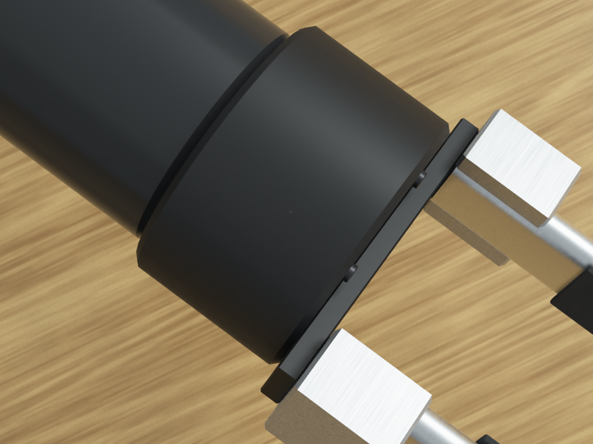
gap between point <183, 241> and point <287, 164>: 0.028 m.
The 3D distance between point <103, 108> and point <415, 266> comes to 0.24 m.
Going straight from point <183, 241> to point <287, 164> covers 0.028 m.
